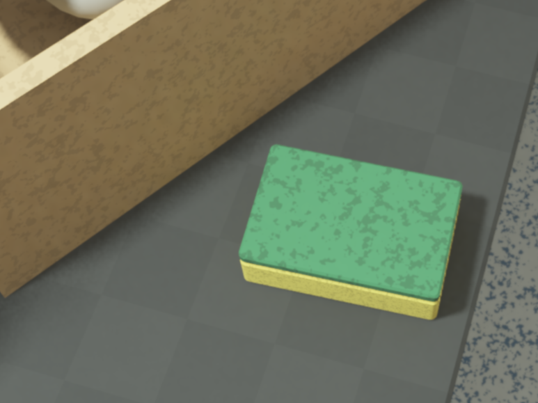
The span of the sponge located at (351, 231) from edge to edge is 6 centimetres.
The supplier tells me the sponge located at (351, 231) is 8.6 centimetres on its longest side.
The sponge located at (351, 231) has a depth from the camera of 48 centimetres.
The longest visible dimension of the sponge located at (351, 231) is 8.6 centimetres.
